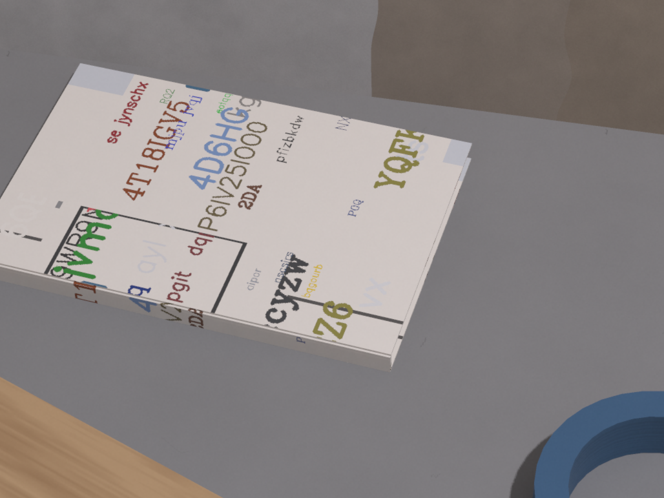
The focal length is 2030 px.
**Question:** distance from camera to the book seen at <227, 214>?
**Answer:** around 0.926 m

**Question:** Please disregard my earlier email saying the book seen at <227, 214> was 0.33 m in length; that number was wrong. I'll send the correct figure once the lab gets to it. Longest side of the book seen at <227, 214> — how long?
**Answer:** around 0.2 m

